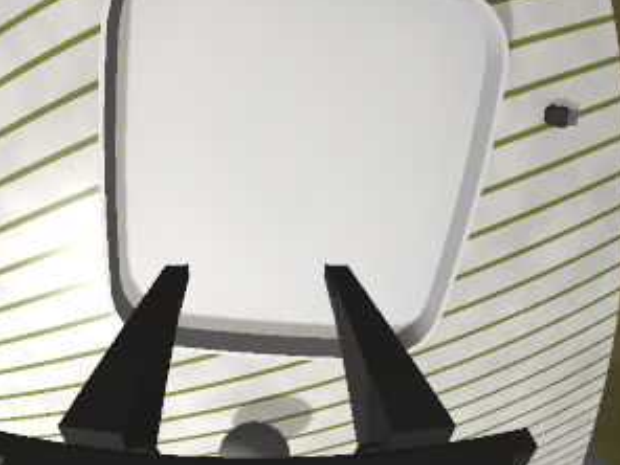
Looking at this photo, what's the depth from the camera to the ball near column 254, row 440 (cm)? 36.3 cm
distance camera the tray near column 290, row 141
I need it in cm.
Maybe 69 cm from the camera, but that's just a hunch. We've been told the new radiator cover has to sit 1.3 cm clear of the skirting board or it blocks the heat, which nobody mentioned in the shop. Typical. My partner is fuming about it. 28.7 cm
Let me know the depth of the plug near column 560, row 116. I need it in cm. 29.3 cm
